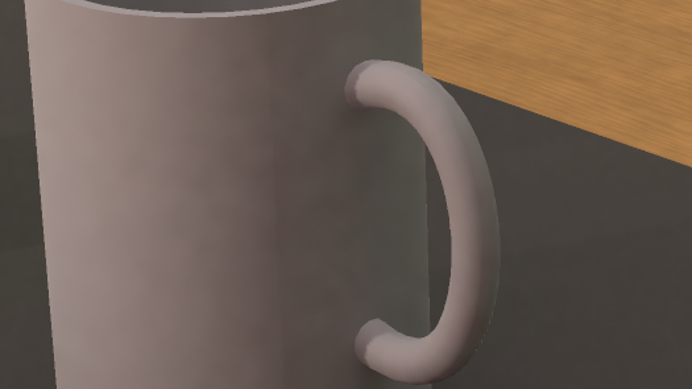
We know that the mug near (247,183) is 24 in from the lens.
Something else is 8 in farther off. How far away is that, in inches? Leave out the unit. 32
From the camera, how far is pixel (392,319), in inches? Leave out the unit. 25.2
